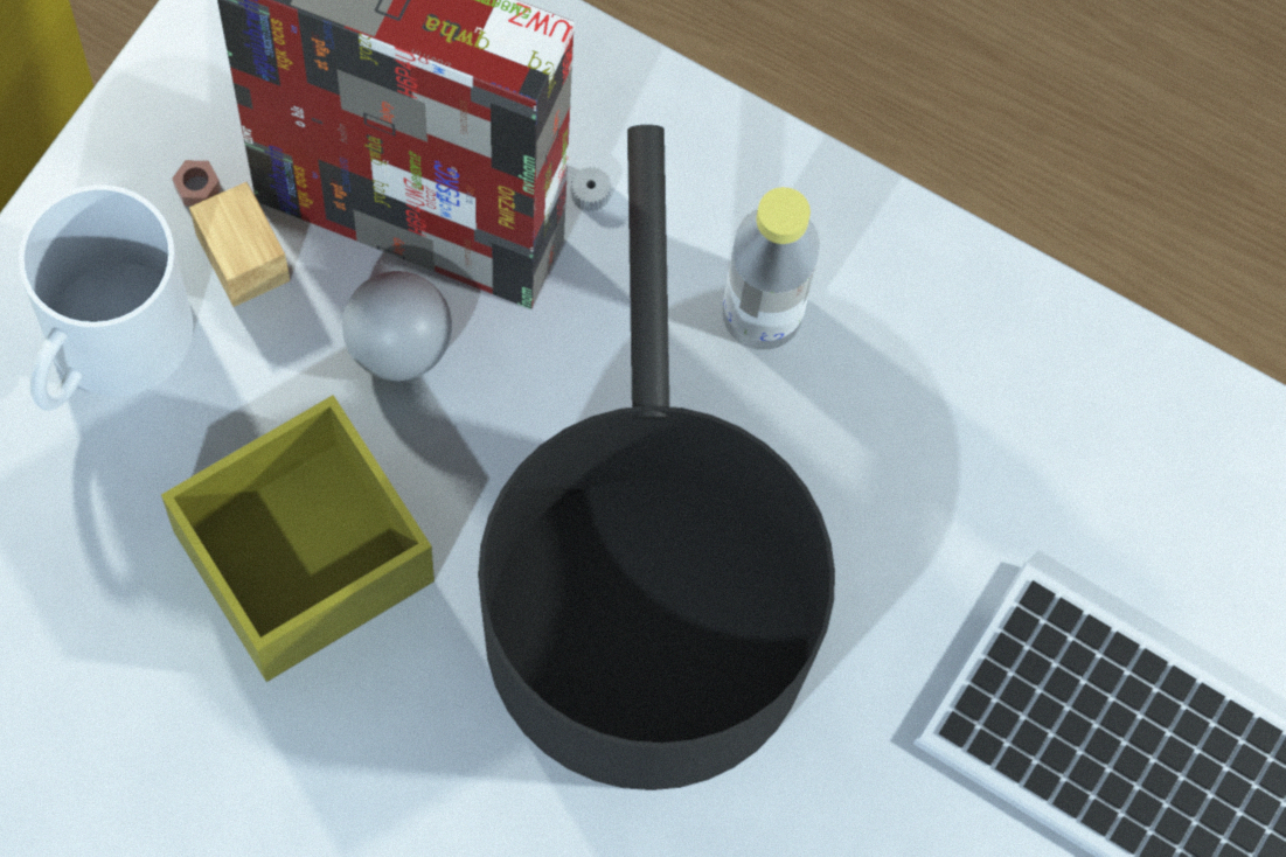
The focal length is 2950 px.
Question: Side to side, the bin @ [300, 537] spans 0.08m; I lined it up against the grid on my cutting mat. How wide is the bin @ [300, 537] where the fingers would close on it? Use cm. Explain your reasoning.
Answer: Actual size ~ 8.0 cm (from the question)
So the width is 8.0 cm.
